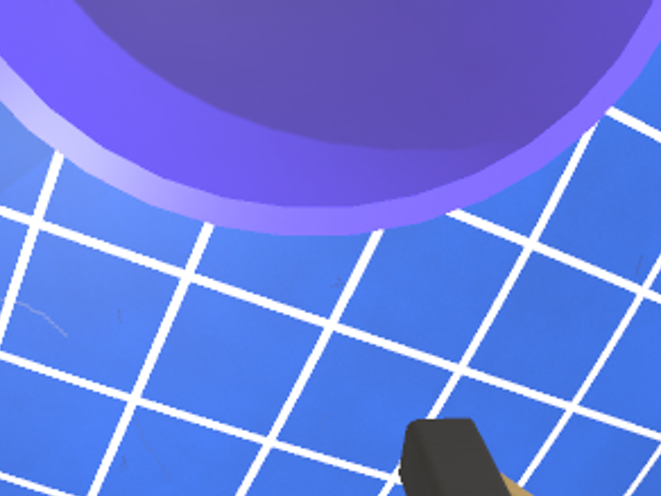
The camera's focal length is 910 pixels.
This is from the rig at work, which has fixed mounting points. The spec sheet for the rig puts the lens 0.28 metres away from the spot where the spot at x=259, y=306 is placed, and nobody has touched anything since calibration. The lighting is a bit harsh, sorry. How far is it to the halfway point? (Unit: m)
0.14 m

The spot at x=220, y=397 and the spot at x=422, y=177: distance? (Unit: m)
0.191 m

